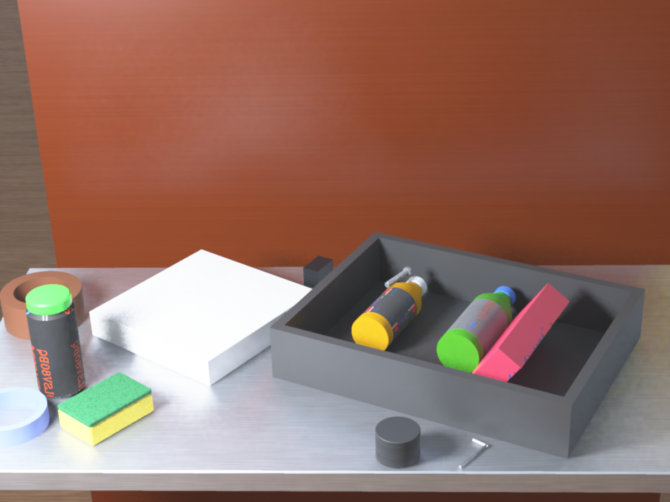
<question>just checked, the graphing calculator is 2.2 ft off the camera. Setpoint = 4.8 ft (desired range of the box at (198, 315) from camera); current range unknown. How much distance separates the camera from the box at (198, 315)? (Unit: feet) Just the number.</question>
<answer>5.6</answer>
